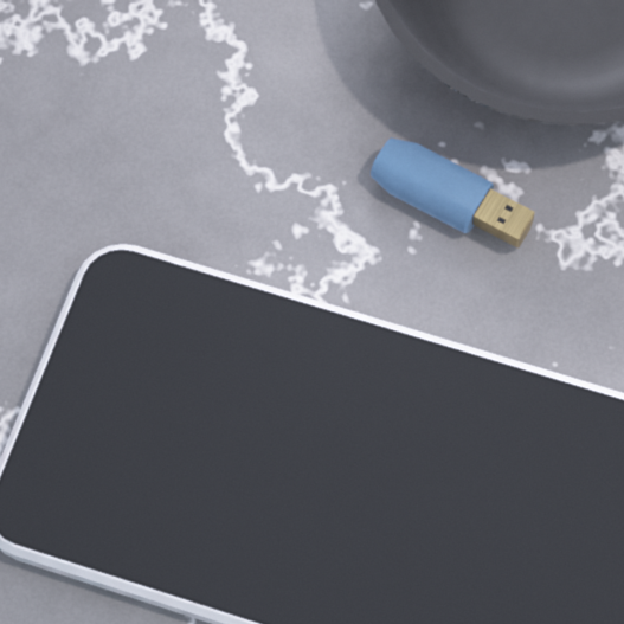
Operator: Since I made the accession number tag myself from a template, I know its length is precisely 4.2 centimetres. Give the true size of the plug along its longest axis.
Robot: 3.9 centimetres.
